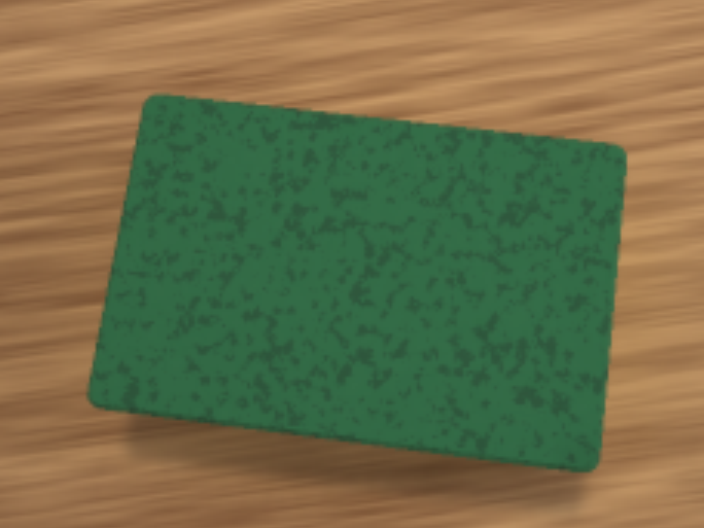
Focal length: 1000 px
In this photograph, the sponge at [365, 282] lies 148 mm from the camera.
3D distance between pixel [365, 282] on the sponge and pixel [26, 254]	67 mm
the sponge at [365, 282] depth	148 mm
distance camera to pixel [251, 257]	151 mm
